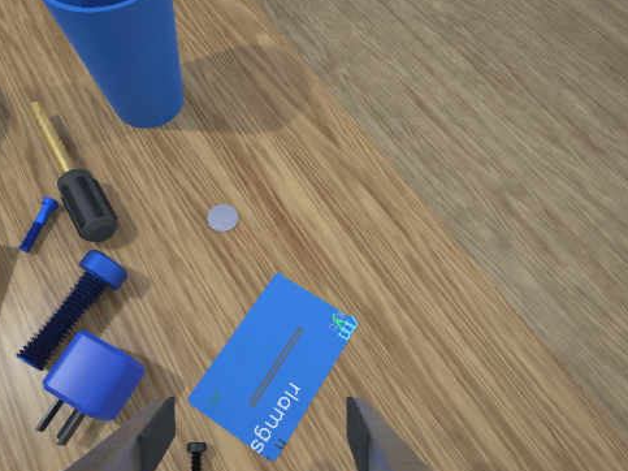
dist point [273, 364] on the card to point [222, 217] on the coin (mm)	93
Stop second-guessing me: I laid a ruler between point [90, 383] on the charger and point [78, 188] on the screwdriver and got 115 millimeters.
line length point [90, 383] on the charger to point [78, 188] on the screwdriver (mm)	115
